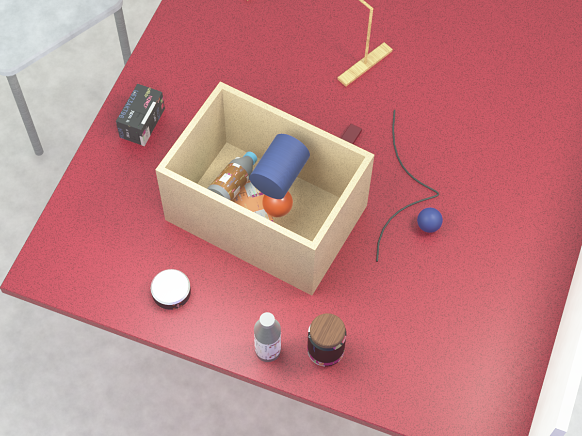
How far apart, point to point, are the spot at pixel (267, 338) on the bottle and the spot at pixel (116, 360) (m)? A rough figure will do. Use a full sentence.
Measured point to point, the spot at pixel (267, 338) on the bottle and the spot at pixel (116, 360) are 1.1 m apart.
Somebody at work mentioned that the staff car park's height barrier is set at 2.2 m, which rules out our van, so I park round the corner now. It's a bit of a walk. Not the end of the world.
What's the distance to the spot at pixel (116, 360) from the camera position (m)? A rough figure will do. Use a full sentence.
The distance from the camera to the spot at pixel (116, 360) is 3.1 m.
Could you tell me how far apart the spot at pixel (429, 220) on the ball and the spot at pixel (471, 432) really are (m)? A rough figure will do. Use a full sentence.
Taking depth into account, the spot at pixel (429, 220) on the ball and the spot at pixel (471, 432) are 0.5 m apart.
